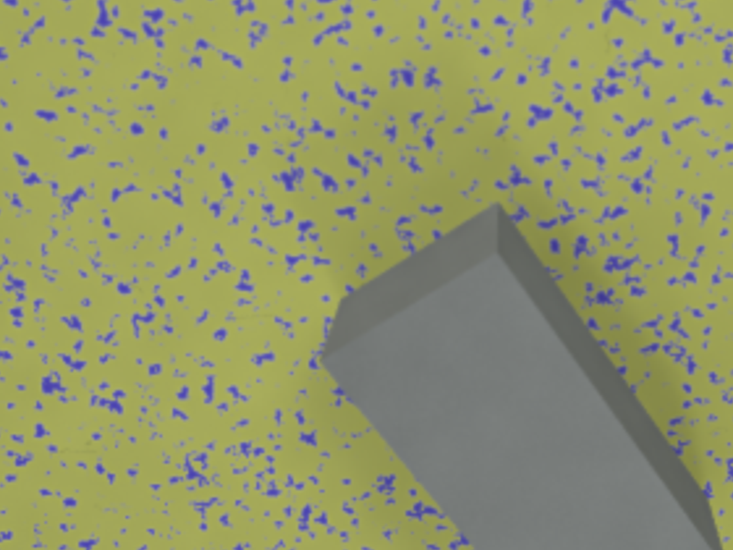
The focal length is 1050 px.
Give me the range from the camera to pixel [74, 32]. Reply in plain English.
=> Looks like 0.181 m.
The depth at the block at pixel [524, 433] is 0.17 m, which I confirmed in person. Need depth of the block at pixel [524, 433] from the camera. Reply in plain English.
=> From what you told me, 0.17 m.
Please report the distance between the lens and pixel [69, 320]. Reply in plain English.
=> That's 0.198 m.
